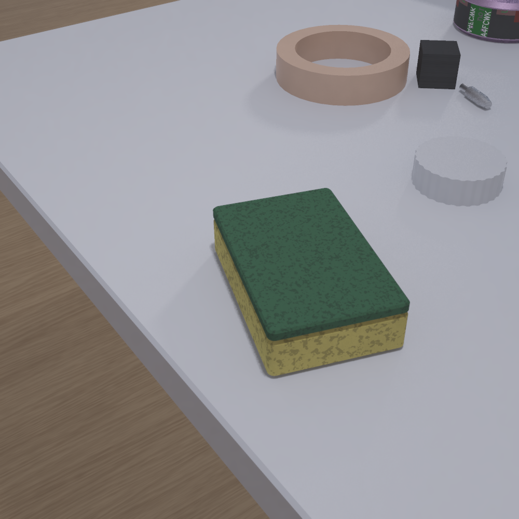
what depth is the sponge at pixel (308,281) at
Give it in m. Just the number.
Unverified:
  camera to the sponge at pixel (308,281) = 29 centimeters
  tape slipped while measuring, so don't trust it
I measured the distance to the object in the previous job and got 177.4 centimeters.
0.342
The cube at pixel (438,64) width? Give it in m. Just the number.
0.032
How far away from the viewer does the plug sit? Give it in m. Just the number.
0.548
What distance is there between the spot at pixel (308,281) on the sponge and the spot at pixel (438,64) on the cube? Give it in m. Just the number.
0.297
